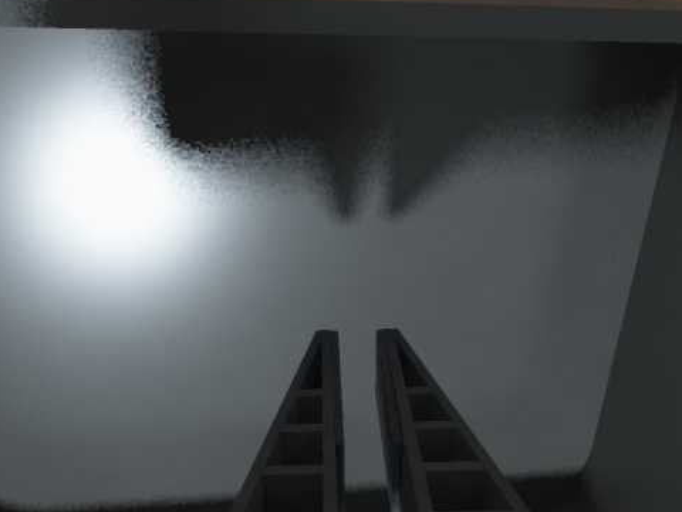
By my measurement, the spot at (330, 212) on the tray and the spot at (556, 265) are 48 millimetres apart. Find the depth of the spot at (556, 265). Depth: 143 millimetres.
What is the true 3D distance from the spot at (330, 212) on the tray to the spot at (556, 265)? The stated value is 48 millimetres.
